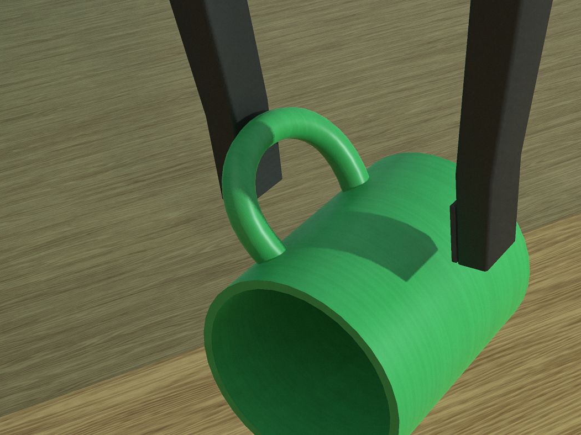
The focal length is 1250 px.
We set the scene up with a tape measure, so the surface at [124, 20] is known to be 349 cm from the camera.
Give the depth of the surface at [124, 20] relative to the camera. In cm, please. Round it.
349 cm
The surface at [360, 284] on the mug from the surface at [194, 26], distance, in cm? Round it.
9 cm
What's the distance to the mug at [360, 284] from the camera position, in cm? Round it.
36 cm
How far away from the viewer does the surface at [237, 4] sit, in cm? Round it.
38 cm
